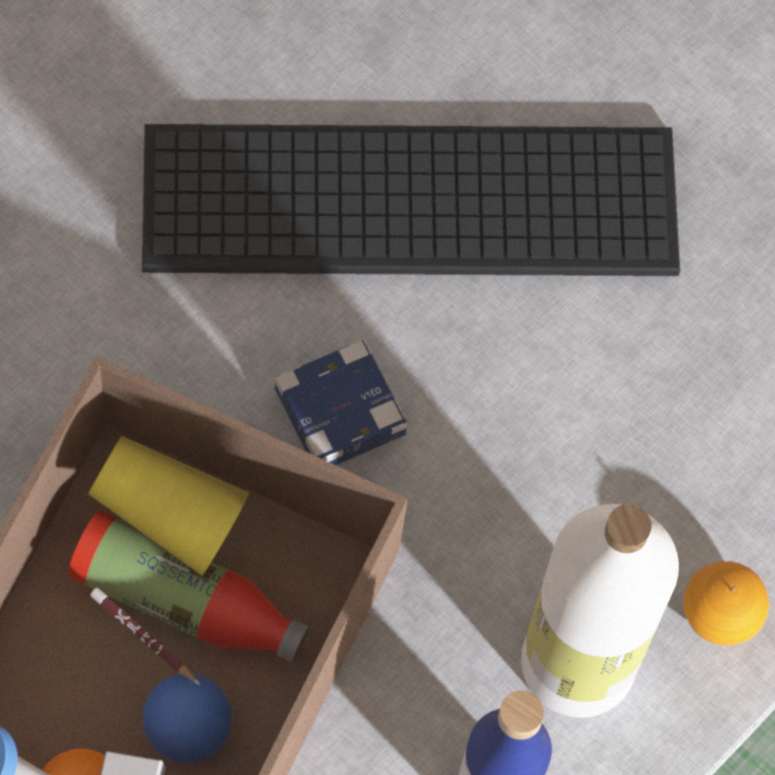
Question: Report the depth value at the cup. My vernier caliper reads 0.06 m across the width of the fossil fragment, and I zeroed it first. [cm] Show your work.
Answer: Real size: about 6.0 cm
Edges: (145, 534), (185, 464)
Apparent size = sqrt((185 - 145)^2 + (534 - 464)^2) = 81 px
Focal length: about 3000 px
Distance = focal length * real size / apparent size = 3000 * 6.0 / 81 = 222.2 cm
